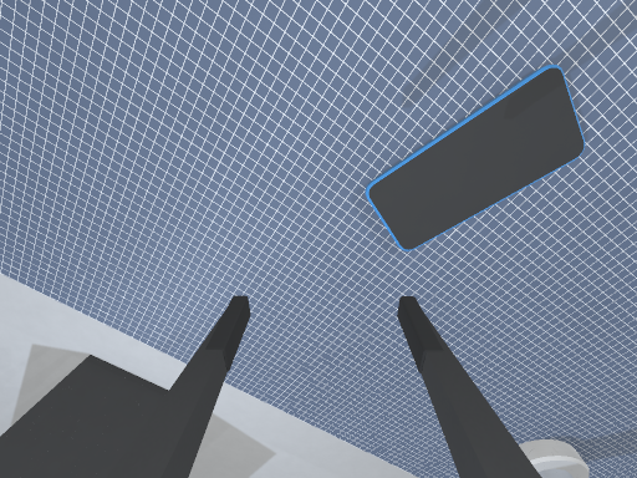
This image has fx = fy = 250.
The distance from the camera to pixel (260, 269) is 9.2 in.
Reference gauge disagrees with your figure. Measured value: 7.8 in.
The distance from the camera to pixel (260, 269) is 7.8 in.
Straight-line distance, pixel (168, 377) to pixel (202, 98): 49.3 in.
